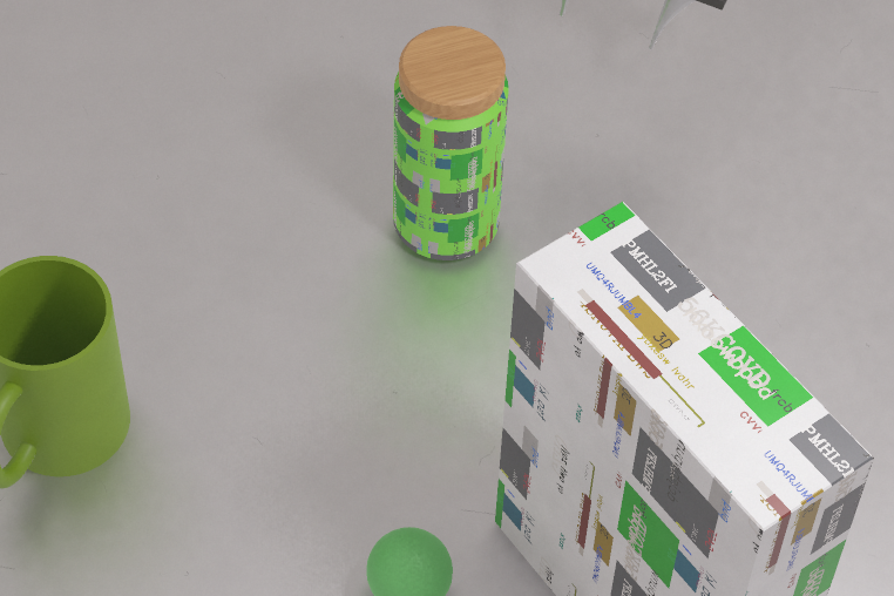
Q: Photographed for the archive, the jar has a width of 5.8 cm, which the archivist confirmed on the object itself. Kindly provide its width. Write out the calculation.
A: Physical span ~ 5.8 cm (your figure)
Answer: 5.8 cm
